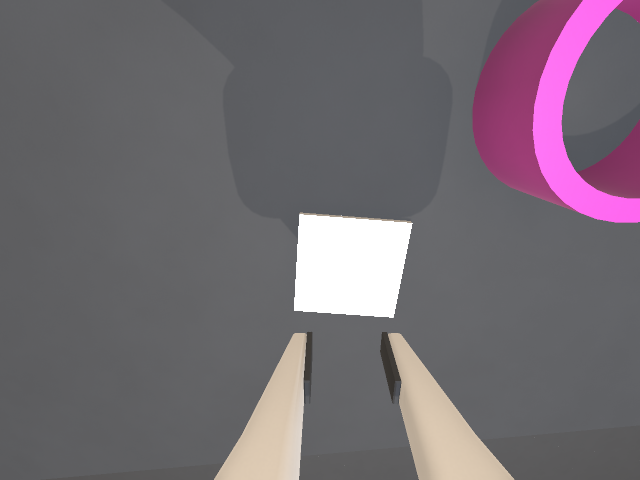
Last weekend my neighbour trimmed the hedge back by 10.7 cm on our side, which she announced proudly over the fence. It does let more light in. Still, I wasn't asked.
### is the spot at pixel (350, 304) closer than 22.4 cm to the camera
yes

